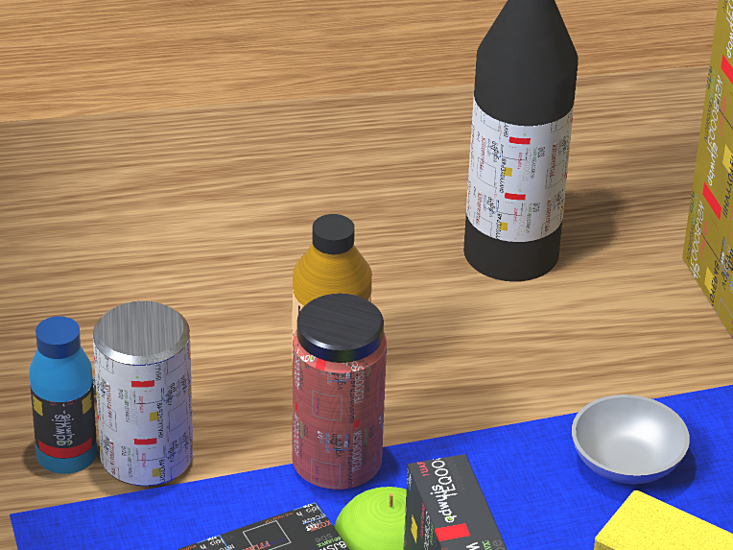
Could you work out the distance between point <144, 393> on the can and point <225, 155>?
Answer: 0.41 m
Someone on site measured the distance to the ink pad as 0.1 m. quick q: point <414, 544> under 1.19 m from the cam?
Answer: No
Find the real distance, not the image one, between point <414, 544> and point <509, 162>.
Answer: 0.41 m
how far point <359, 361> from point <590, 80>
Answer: 0.56 m
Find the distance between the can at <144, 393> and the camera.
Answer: 1.66 m
